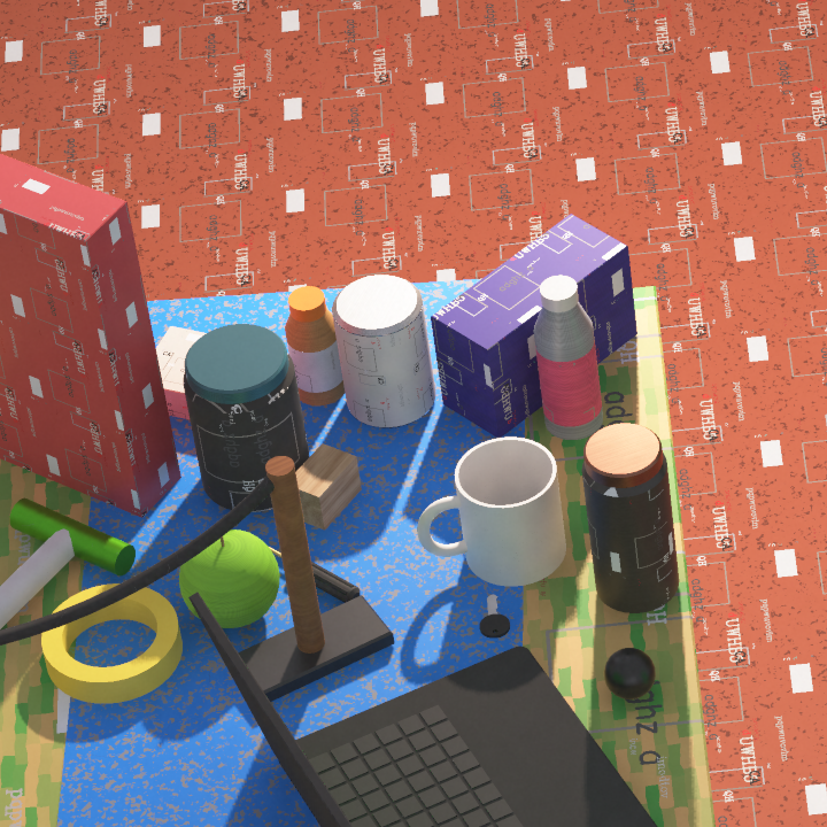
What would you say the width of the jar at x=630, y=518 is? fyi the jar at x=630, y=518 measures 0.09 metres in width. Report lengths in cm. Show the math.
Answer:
Physical size = 9.0 cm (from the question)
Answer: 9.0 cm
